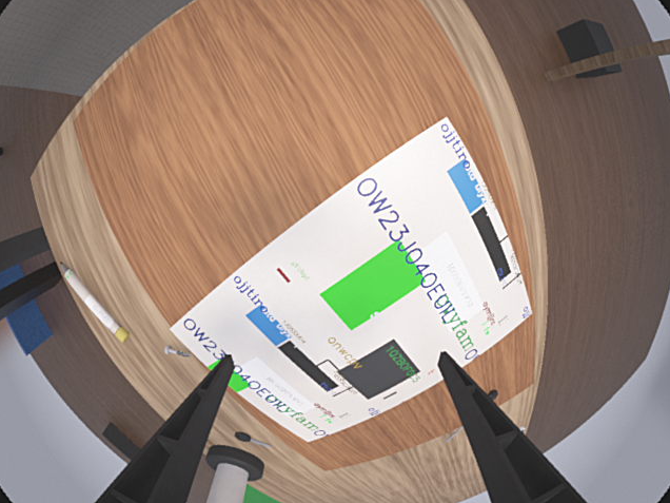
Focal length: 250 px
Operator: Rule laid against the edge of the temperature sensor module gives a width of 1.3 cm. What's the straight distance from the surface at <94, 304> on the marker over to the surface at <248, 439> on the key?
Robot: 24.6 cm
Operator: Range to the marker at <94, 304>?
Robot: 18.4 cm
